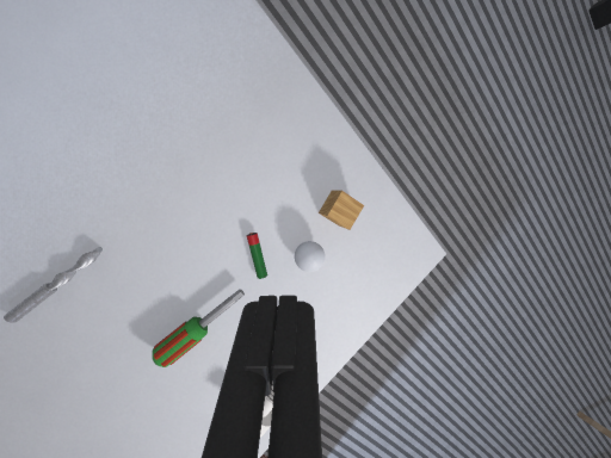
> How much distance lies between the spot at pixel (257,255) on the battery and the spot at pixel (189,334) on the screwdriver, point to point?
~0.089 meters.
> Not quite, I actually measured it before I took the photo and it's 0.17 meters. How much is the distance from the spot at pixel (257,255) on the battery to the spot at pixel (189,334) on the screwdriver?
0.17 meters.
